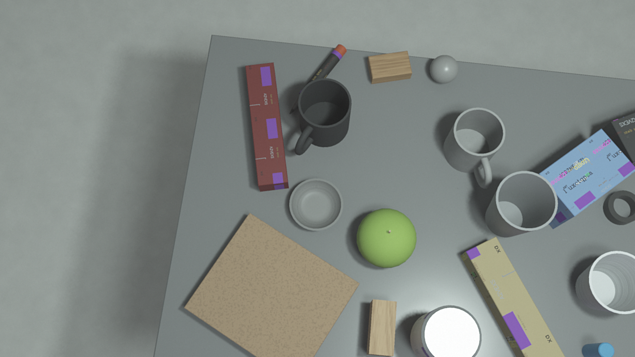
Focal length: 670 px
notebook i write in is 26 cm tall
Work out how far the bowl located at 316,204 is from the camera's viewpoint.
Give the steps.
Actual size ≈ 7.7 cm
Endpoints: (289, 204), (343, 204)
Apparent size = 343 - 289 = 54 px
Depth = focal length * actual size / apparent size = 670 * 7.7 / 54 = 95.5 cm
